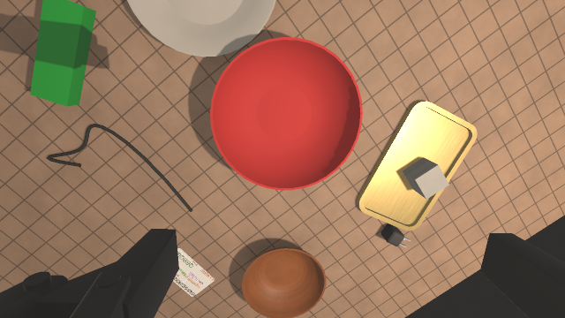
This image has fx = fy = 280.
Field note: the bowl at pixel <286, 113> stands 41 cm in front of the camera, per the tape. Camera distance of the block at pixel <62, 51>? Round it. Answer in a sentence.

That's 35 cm.

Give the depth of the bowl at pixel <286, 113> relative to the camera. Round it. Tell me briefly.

41 cm.

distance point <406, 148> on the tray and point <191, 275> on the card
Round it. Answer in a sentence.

I get 41 cm.

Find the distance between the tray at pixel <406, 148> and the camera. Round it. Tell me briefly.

Depth: 44 cm.

